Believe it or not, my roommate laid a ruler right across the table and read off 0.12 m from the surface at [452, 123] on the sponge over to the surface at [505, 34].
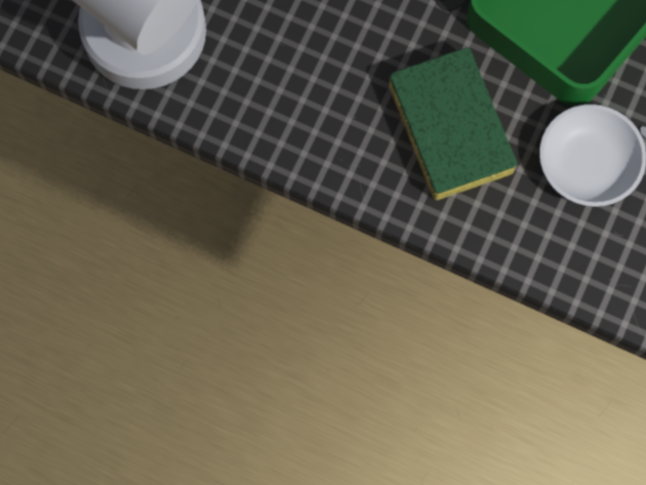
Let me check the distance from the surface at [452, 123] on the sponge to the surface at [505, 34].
0.12 m.
